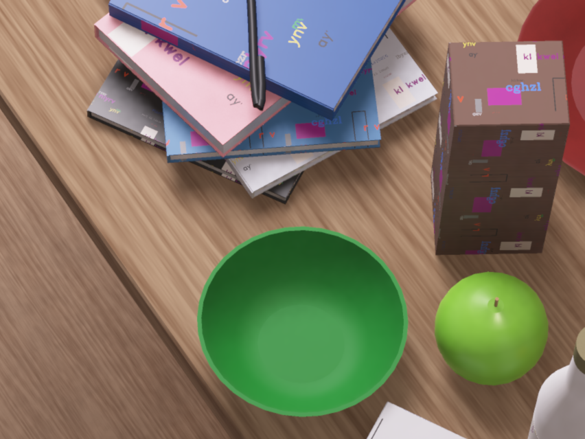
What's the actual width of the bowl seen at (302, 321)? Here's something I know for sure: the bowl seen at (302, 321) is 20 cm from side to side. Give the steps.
True size = 20.0 cm (your figure)
No estimate is needed, so the answer is 20.0 cm.
